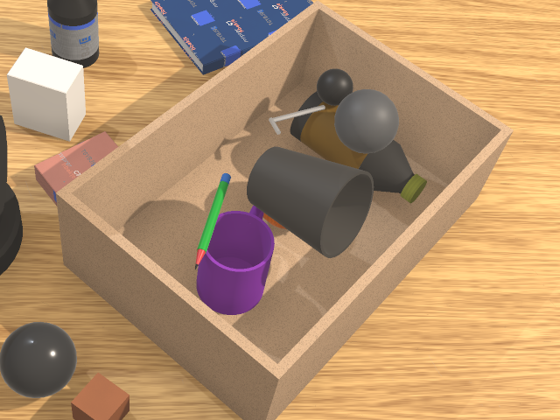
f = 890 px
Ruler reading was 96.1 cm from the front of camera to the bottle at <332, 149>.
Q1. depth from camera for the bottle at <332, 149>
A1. The depth is 96.1 cm.

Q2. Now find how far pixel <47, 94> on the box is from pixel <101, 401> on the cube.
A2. It comes to 33.4 cm.

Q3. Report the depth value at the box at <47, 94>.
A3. That's 91.8 cm.

